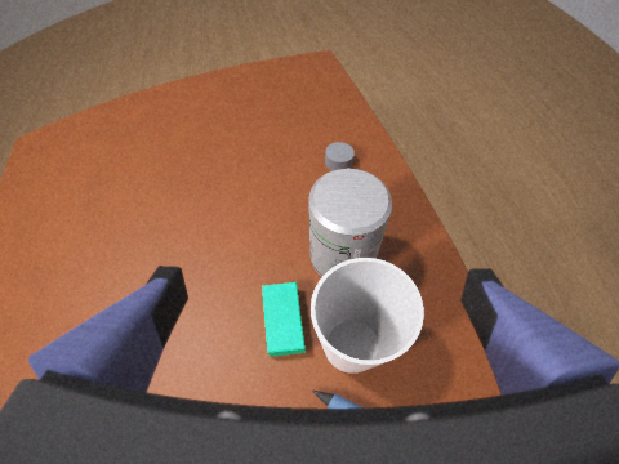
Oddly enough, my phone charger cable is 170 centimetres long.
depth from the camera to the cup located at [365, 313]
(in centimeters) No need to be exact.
33 centimetres
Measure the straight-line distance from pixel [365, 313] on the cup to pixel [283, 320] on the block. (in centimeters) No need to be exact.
8 centimetres
